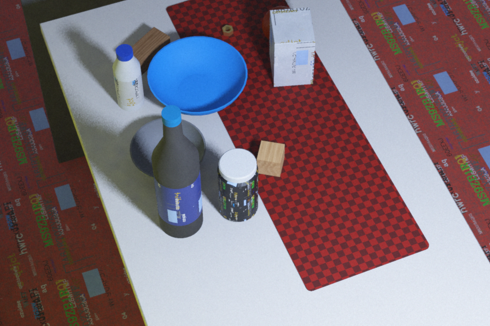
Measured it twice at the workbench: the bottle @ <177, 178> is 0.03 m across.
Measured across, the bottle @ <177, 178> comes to 0.03 m.
